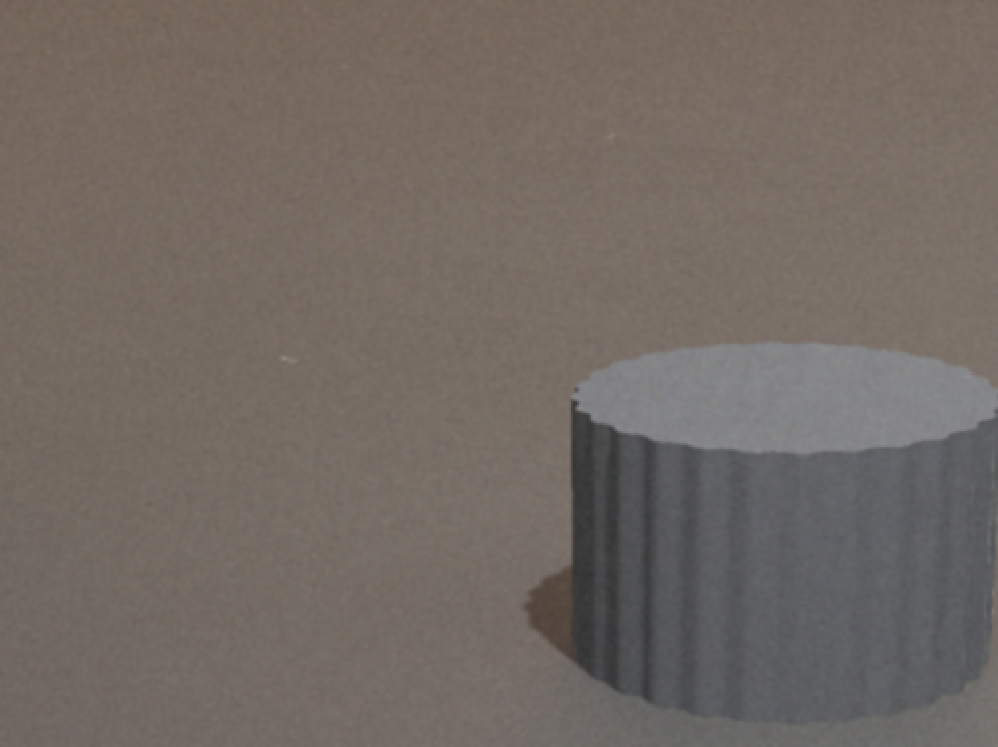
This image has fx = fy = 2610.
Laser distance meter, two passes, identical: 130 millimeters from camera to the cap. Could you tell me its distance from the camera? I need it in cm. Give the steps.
Depth = 13.0 cm (from the question)
No estimate is needed, so the answer is 13.0 cm.
